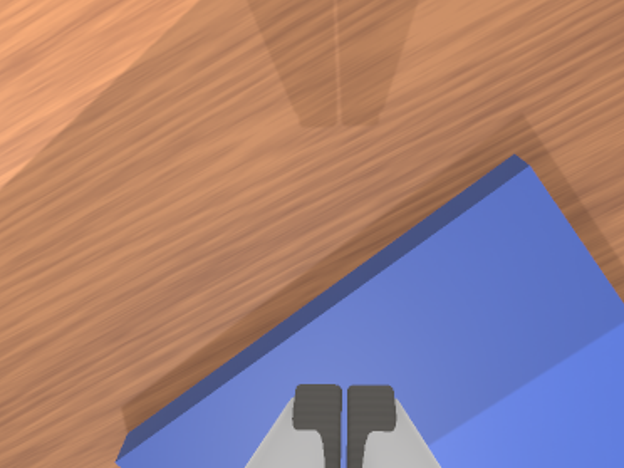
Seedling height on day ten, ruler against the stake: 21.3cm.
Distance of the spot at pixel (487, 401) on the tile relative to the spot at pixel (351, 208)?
Measured point to point, the spot at pixel (487, 401) on the tile and the spot at pixel (351, 208) are 5.1cm apart.
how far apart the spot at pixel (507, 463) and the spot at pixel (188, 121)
The Euclidean distance from the spot at pixel (507, 463) to the spot at pixel (188, 121) measures 10.2cm.
